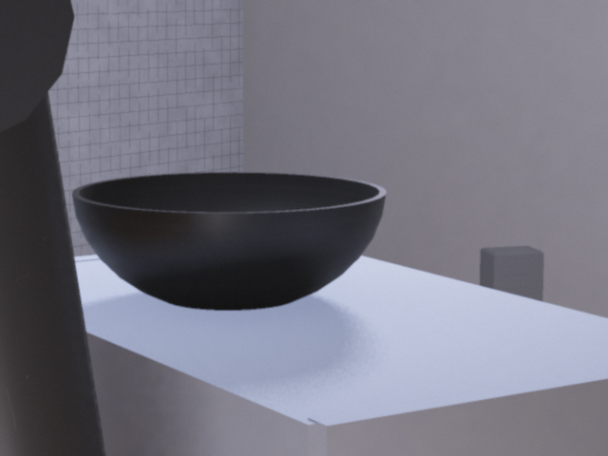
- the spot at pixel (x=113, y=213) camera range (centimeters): 72.1
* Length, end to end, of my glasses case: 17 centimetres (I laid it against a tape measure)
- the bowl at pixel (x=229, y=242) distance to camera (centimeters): 70.8
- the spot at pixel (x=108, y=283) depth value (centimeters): 81.2
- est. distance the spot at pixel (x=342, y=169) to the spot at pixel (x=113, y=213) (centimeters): 366.8
